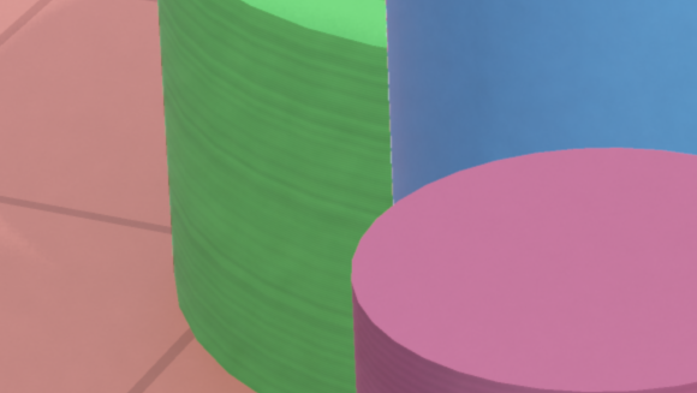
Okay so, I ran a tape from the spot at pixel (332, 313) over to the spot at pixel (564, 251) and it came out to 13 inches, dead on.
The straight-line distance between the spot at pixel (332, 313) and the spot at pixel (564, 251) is 13 inches.
